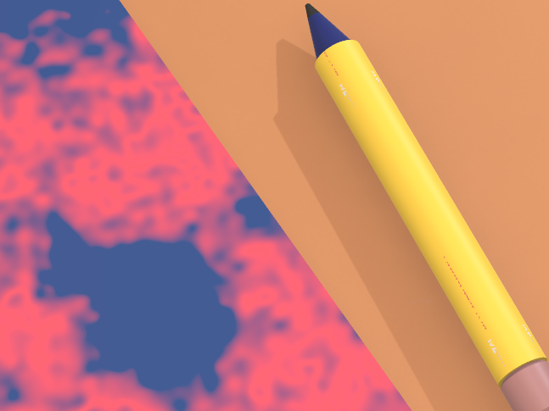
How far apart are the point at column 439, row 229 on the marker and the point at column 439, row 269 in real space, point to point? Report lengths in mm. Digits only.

9

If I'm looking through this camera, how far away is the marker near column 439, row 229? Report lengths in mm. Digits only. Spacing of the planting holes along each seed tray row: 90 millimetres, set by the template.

385

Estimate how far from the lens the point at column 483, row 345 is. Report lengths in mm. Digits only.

376

